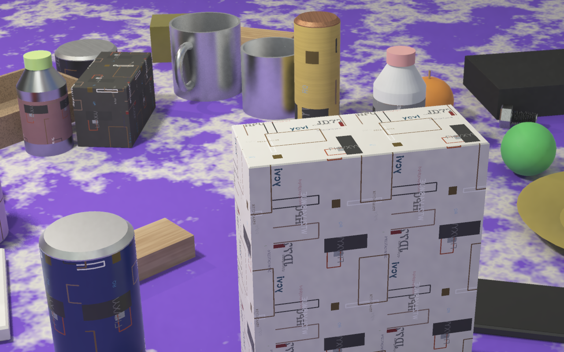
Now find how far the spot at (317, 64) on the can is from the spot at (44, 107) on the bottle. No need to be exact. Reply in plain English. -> It's about 31 cm.
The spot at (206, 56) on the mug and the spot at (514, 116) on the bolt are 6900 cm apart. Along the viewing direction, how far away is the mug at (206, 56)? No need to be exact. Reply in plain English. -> The mug at (206, 56) sits about 118 cm away.
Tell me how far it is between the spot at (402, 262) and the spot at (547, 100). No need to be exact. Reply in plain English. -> roughly 59 cm
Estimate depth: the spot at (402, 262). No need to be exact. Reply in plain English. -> Around 61 cm.
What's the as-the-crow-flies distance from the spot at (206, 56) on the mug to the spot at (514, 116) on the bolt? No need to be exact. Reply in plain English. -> That 6900 cm doesn't fit this picture. I'd estimate 38 cm.
